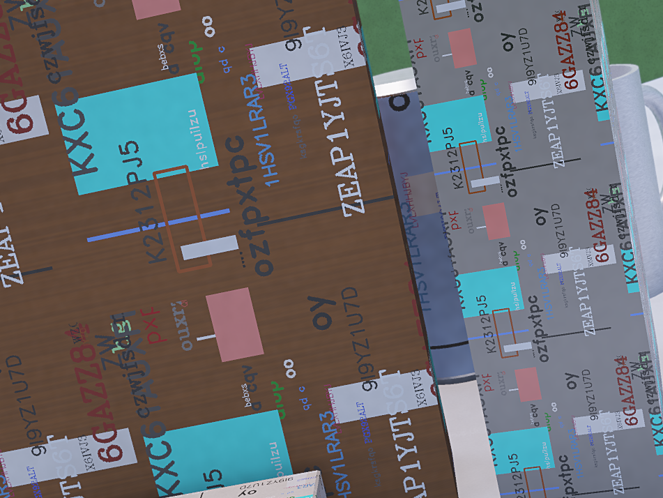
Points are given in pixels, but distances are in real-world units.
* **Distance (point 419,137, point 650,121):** 57.4 centimetres
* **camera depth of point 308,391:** 44.9 centimetres
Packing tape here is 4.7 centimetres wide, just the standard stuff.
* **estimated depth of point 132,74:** 42.6 centimetres
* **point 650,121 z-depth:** 108.1 centimetres
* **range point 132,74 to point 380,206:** 9 centimetres
